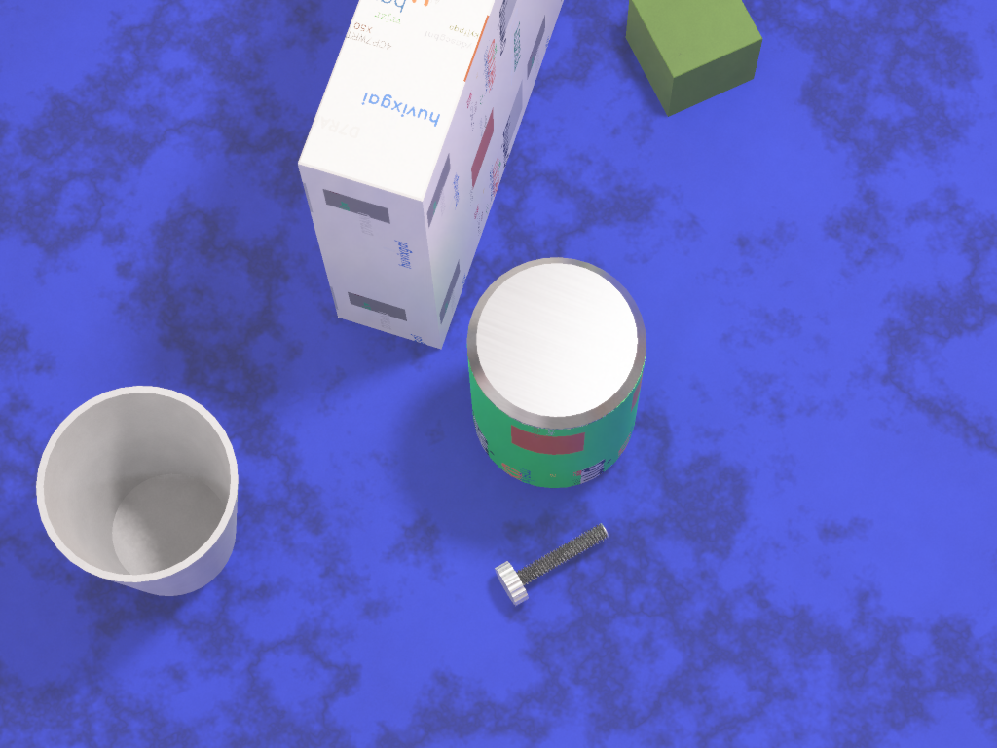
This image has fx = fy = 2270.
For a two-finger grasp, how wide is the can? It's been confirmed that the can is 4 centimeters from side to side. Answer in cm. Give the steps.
Physical span = 4.0 cm (your figure)
There's nothing to calculate: the width is 4.0 cm.
